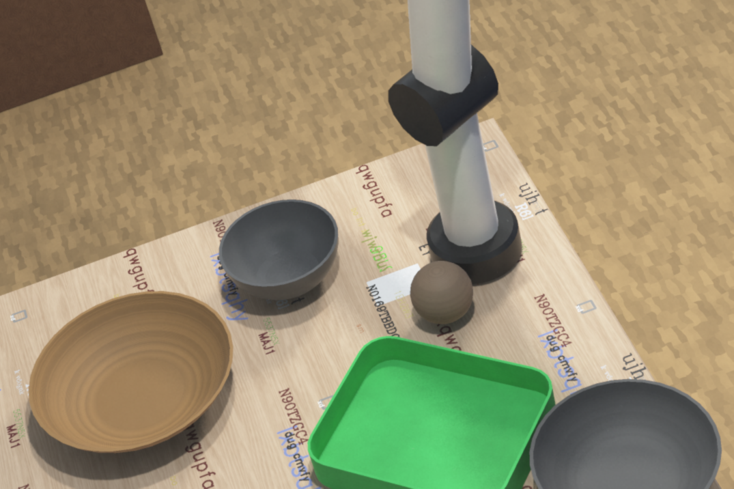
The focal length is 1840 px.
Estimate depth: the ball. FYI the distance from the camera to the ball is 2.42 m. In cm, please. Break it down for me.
Depth ≈ 242.0 cm (your figure)
Answer: 242.0 cm
